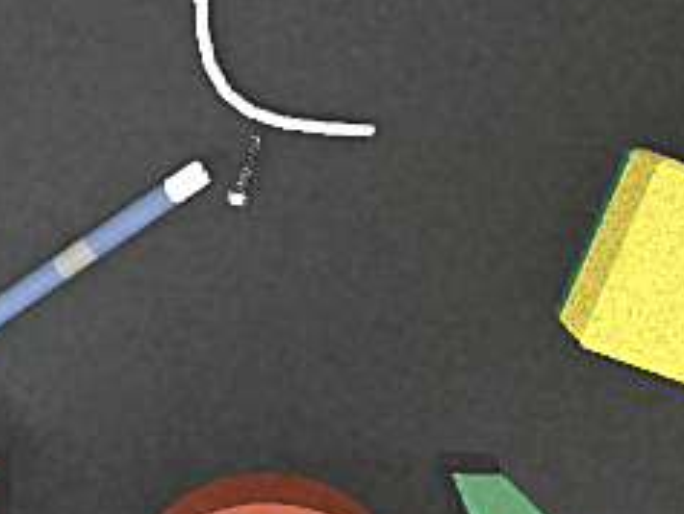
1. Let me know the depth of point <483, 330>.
approx. 39.2 centimetres
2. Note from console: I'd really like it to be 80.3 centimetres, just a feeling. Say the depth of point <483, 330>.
approx. 39.2 centimetres
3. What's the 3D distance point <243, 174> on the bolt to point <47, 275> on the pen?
approx. 7.9 centimetres
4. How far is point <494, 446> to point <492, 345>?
approx. 4 centimetres
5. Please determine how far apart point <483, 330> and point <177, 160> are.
approx. 12.9 centimetres
